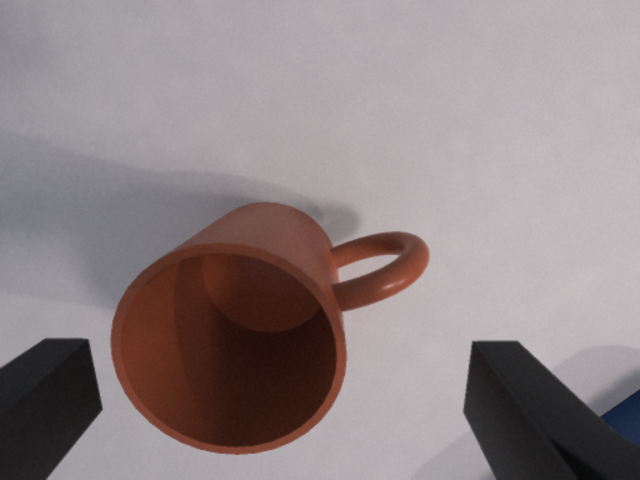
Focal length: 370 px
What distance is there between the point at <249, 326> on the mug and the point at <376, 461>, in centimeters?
About 11.5 centimetres.

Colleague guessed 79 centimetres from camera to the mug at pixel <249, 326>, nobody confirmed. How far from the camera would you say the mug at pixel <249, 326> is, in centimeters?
About 19.4 centimetres.

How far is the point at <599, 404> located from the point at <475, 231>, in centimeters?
About 12.8 centimetres.

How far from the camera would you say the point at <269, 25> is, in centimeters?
About 16.2 centimetres.

